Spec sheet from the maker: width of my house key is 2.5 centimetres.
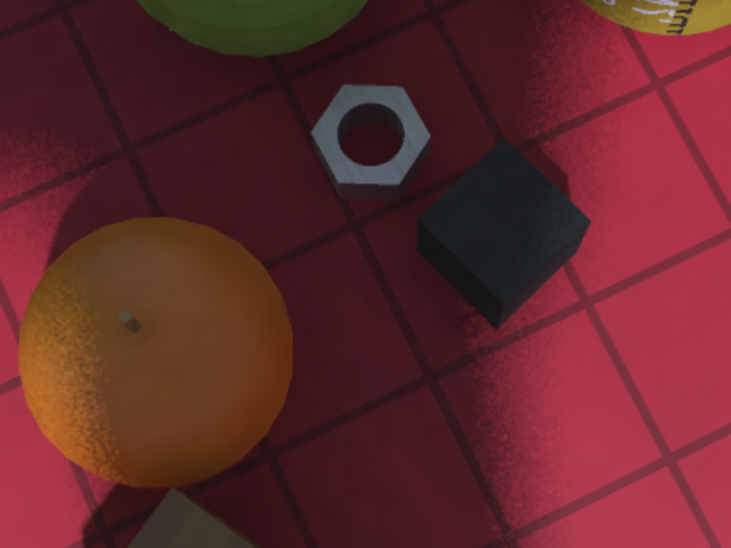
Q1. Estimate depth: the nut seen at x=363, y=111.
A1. In camera coordinates, the nut seen at x=363, y=111 has a depth of 35.3 centimetres.

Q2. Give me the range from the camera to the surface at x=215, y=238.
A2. Seen from the camera, the surface at x=215, y=238 lies at a depth of 31.1 centimetres.

